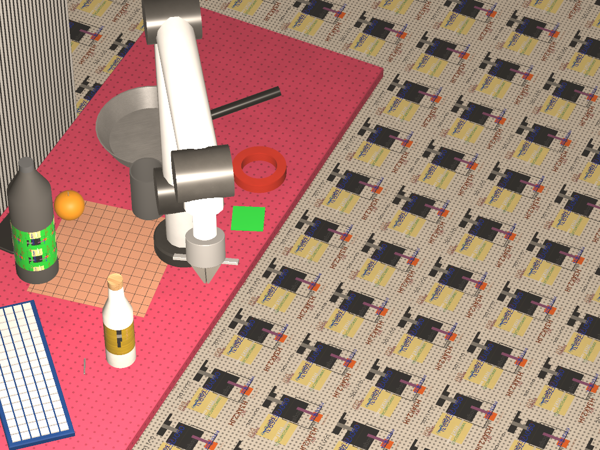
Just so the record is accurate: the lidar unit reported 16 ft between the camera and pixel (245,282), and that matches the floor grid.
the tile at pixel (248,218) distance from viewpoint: 13.6 ft
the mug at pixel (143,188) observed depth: 13.5 ft
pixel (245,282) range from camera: 16 ft
